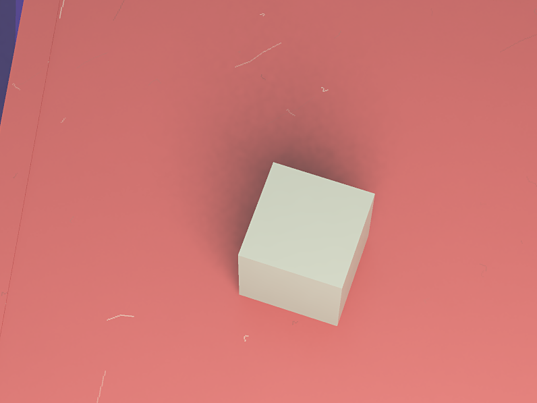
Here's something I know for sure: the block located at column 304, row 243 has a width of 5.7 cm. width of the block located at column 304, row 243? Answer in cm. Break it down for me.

Physical size = 5.7 cm (your figure)
There's nothing to calculate: the width is 5.7 cm.
